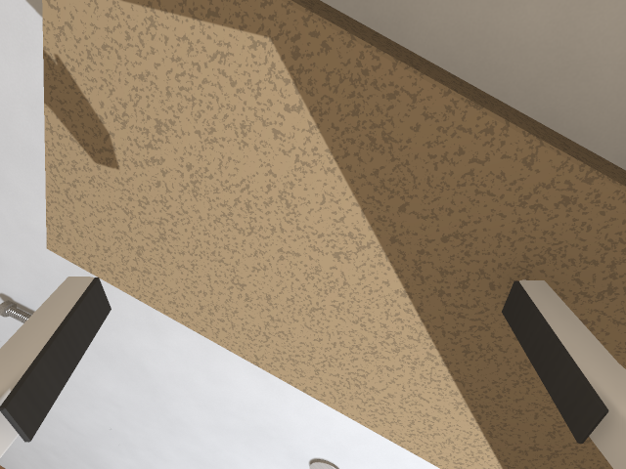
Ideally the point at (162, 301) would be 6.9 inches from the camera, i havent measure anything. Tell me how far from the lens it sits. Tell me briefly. 5.8 inches or so.
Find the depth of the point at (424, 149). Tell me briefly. I'd estimate 3.5 inches.
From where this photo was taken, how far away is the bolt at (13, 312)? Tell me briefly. Close to 9 inches.
